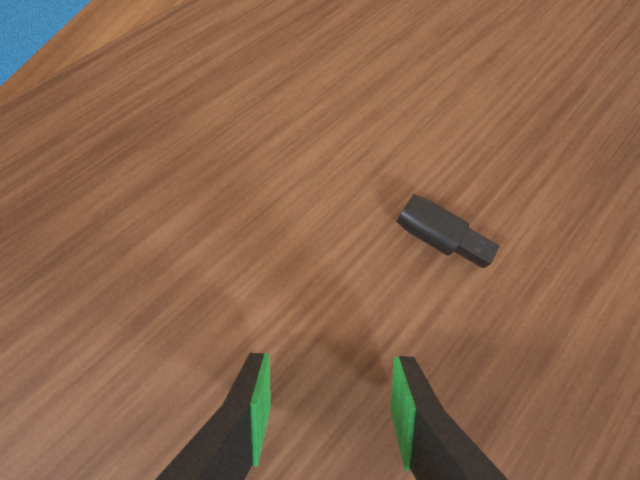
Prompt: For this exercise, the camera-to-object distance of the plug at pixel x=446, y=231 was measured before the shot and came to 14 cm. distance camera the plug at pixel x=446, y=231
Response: 14 cm

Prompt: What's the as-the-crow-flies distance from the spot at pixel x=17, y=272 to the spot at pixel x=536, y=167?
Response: 21 cm

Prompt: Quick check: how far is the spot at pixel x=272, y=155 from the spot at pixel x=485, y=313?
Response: 10.4 cm

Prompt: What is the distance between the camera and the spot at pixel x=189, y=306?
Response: 13.2 cm

